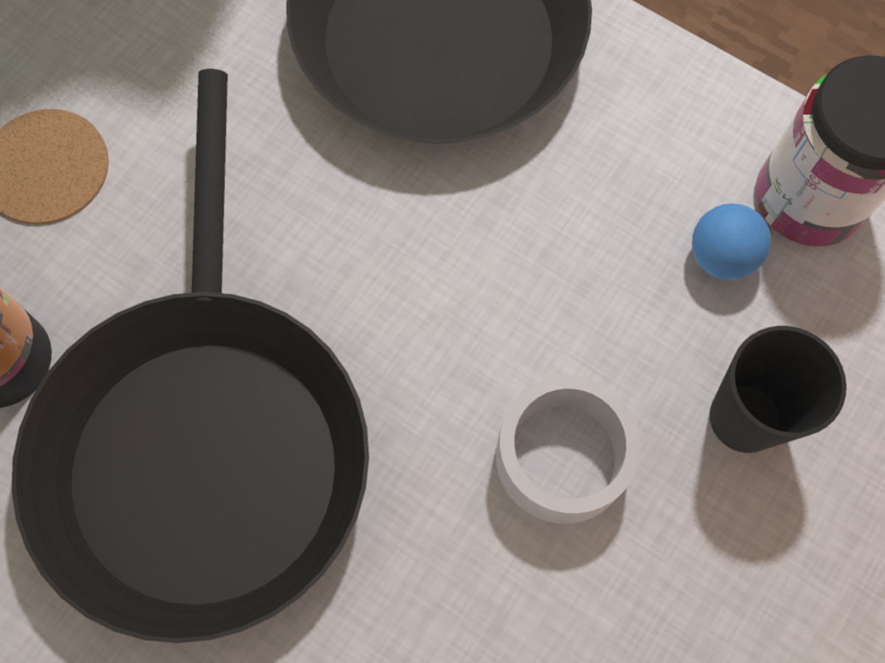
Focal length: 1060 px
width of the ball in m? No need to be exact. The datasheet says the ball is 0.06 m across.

0.06

